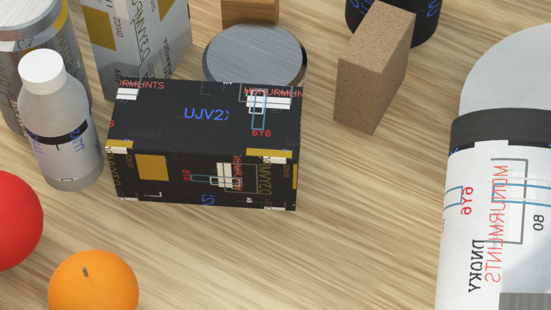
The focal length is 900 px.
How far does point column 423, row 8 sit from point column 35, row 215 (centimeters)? 34.4 cm
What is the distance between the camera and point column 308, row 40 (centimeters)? 77.8 cm
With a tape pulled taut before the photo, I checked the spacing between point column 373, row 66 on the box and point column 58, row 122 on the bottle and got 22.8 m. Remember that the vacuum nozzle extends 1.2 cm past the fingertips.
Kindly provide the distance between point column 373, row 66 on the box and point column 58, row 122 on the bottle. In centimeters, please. That 22.8 m doesn't fit this picture. I'd estimate 22.8 cm.
